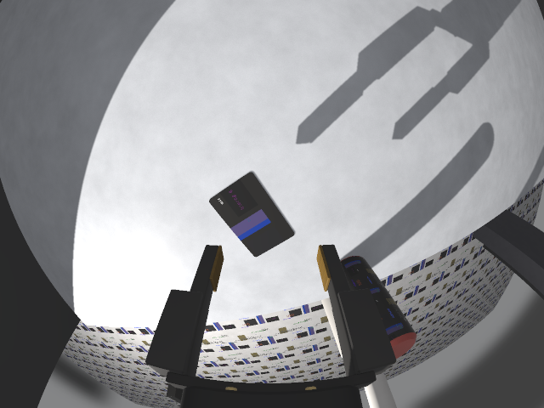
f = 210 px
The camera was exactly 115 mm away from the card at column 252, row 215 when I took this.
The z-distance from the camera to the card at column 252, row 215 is 115 mm.
